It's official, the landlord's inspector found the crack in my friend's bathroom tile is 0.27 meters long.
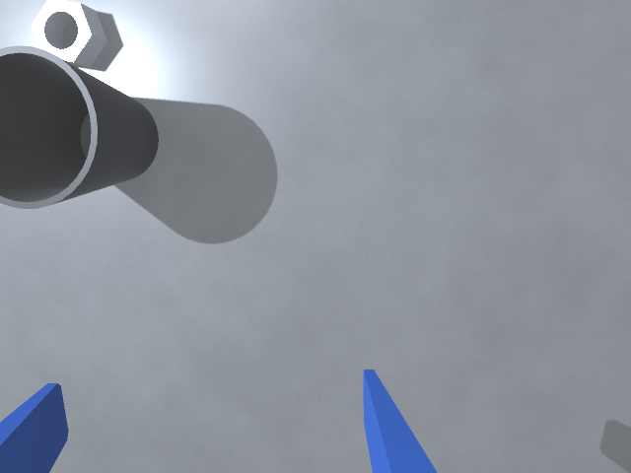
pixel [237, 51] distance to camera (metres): 0.319
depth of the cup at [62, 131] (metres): 0.321
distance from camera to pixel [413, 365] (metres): 0.324
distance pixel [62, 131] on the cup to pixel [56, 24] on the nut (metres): 0.062
